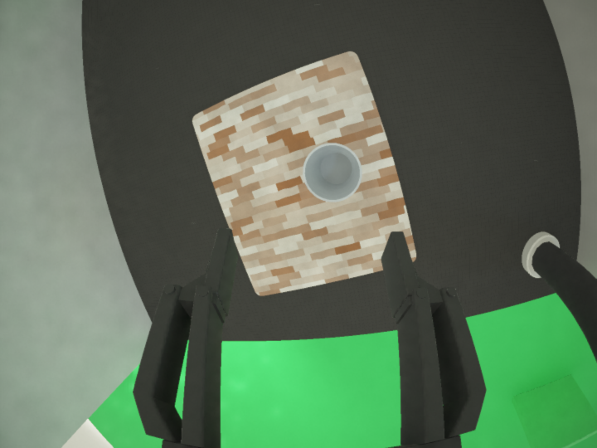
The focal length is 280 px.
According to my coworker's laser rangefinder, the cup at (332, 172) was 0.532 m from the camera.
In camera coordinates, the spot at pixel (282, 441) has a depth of 2.013 m.
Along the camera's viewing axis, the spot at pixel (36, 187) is 0.461 m out.
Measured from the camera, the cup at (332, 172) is 0.532 m away.
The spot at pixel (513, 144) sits 0.442 m from the camera.
